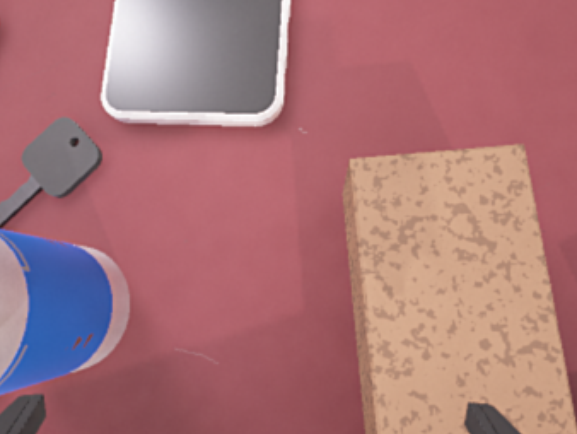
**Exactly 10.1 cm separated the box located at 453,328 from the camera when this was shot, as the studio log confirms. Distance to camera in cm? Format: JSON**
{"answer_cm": 10.1}

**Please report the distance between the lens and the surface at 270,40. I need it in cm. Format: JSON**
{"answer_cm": 14.9}

